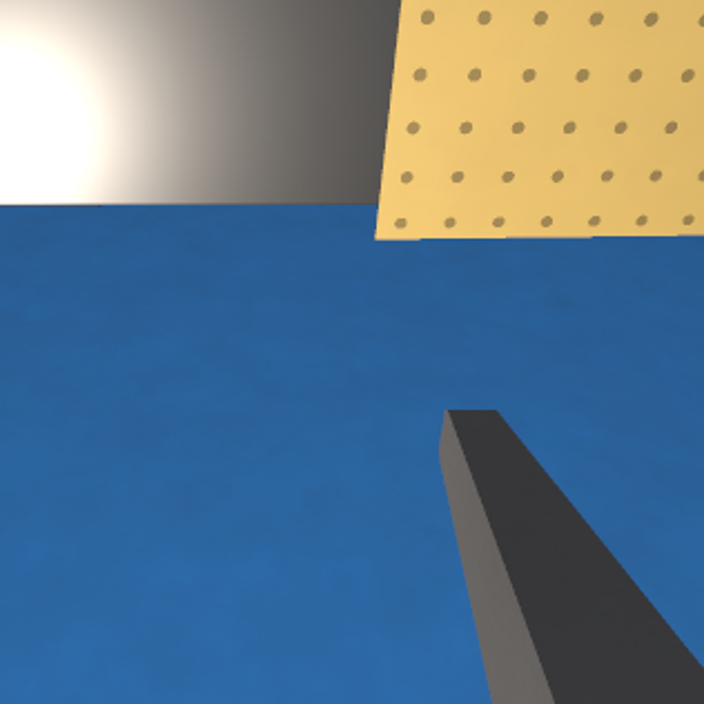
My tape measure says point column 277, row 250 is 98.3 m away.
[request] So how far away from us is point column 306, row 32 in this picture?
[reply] About 34.9 centimeters from the camera.
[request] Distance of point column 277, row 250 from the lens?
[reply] About 98.3 centimeters, going by the photo. Is 98.3 m a typo?
